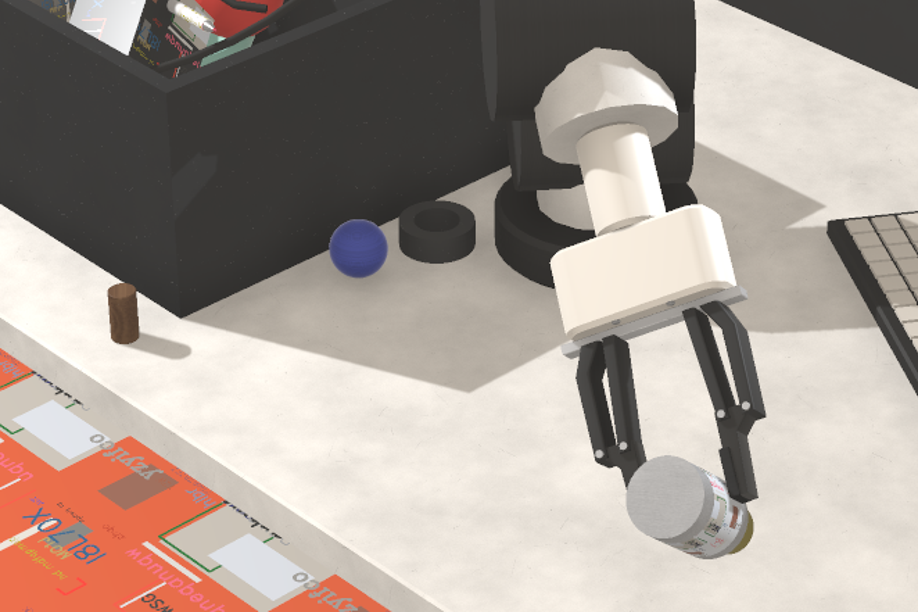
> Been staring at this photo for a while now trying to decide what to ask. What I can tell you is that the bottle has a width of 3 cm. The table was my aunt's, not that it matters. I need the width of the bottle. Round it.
3 cm
